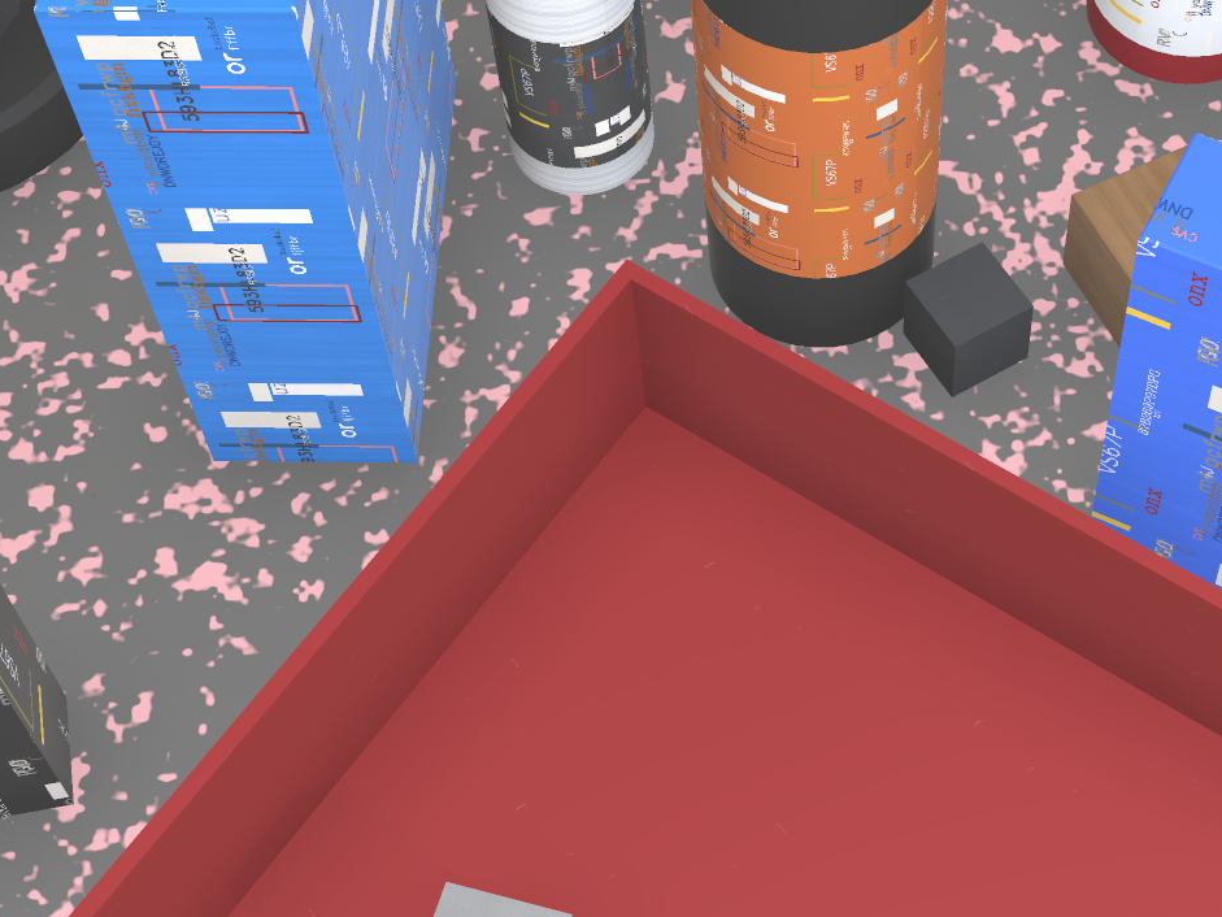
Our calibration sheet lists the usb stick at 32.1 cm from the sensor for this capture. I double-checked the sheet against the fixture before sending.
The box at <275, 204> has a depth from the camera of 73.7 cm.
